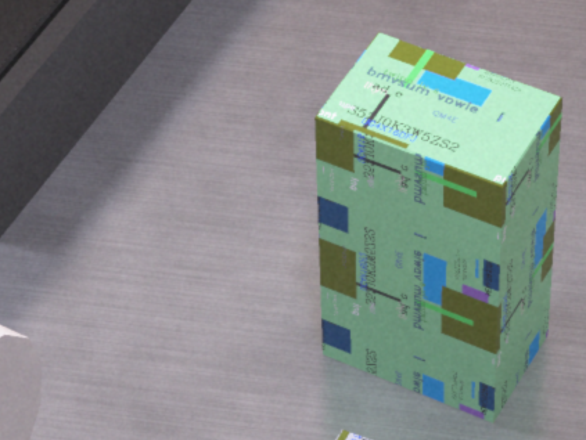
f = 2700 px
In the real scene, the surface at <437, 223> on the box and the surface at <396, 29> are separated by 28.4 centimetres, point to point.
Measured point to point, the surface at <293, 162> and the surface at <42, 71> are 14.1 centimetres apart.
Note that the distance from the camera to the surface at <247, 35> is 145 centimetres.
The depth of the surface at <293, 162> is 138.6 centimetres.
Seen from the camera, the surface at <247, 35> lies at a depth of 145 centimetres.
